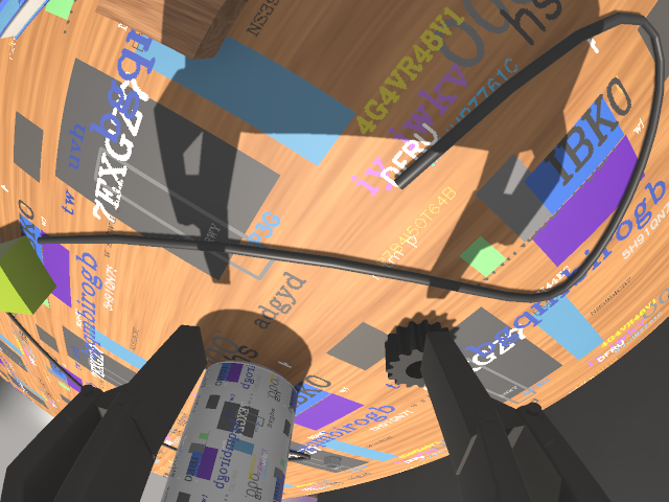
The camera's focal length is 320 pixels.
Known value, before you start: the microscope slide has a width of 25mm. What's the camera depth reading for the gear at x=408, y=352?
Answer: 143mm
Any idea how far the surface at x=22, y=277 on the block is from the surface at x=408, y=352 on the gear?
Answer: 243mm
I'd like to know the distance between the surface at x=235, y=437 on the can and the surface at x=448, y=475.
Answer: 523mm
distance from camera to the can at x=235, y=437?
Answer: 140mm
